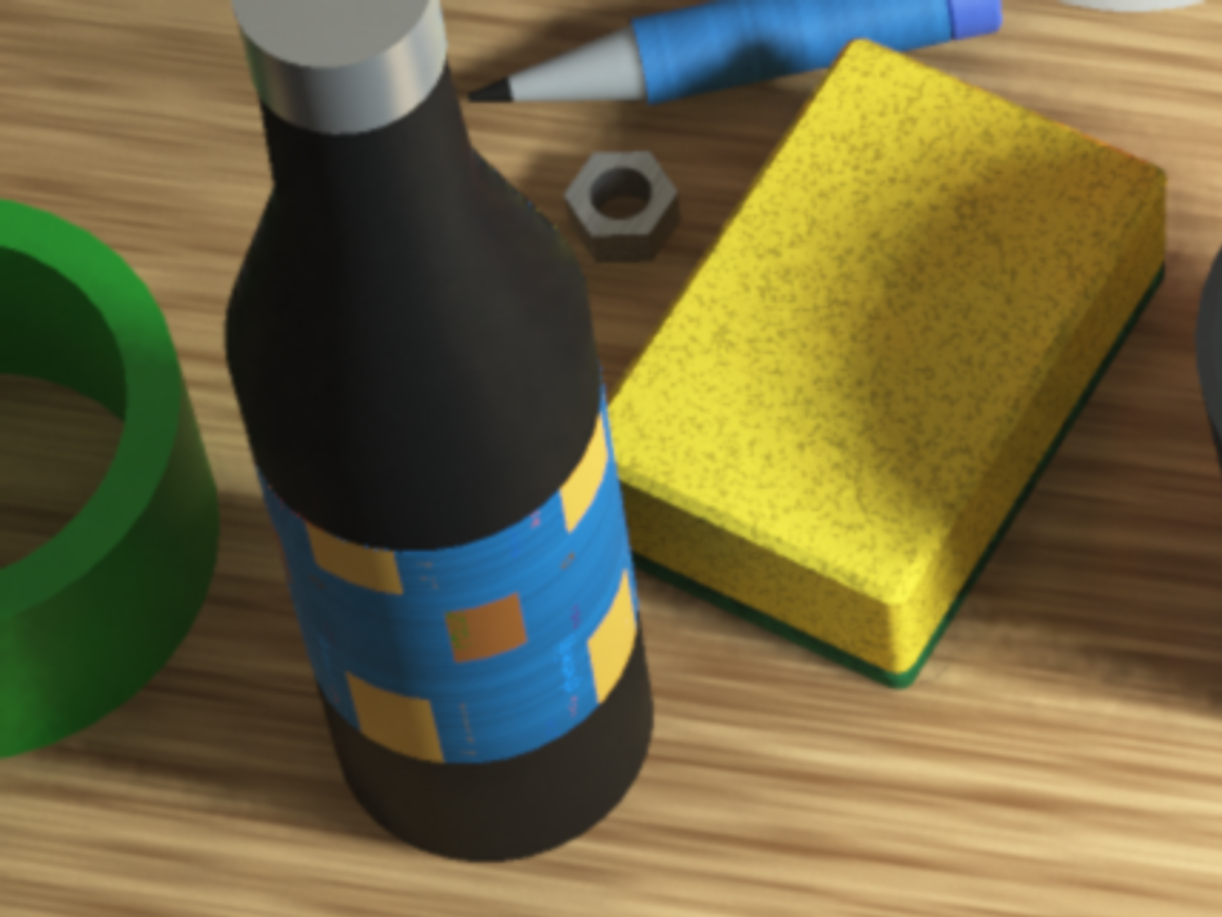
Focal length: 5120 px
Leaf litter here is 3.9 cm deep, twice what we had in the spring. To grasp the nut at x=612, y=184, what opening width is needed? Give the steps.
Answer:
Depth ≈ 99.9 cm
Edge pixels: (566, 207), (678, 207)
Span in pixels = 678 - 566 = 112 px
Physical span = depth × span in pixels / focal length = 99.9 × 112 / 5120 = 2.2 cm
